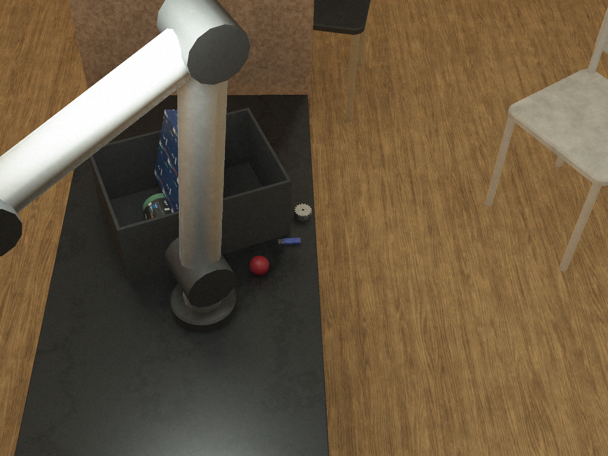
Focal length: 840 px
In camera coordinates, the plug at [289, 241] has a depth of 1.9 metres.
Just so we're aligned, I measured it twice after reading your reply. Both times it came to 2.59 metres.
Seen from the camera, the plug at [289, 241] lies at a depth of 2.59 metres.
